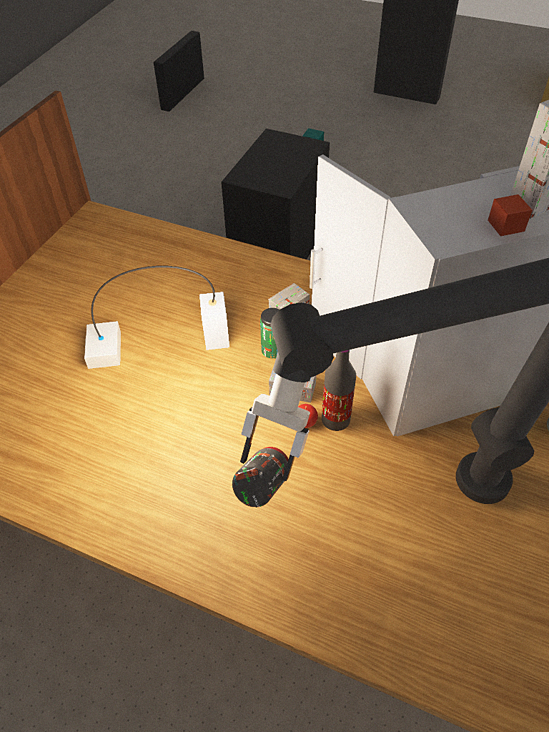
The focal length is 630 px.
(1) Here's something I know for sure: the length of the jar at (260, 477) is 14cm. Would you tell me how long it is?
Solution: 14cm.
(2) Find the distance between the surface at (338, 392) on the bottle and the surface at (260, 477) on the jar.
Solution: About 37.5cm.
